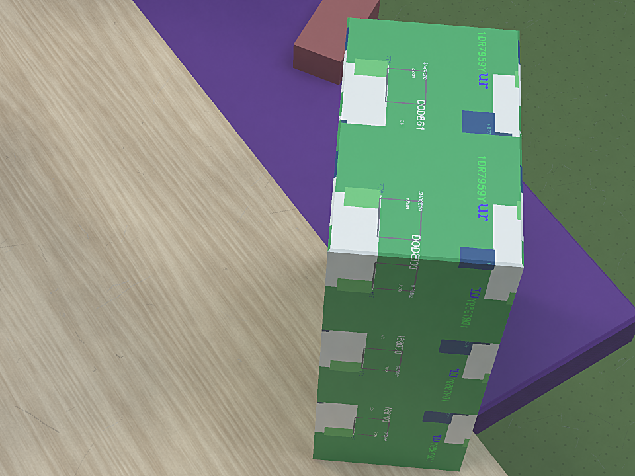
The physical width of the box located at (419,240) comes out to 2.4 inches.
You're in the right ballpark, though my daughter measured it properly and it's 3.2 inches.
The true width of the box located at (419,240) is 3.2 inches.
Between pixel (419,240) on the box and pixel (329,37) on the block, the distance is 13.9 inches.
